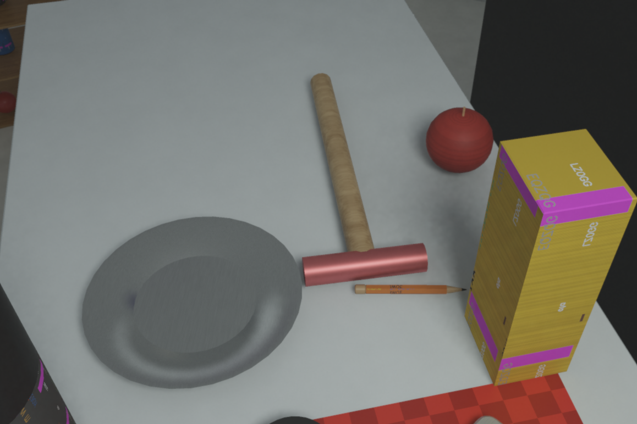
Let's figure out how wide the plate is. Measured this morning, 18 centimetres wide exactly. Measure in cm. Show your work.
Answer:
True size ≈ 18.0 cm, as given
No estimate is needed, so the answer is 18.0 cm.
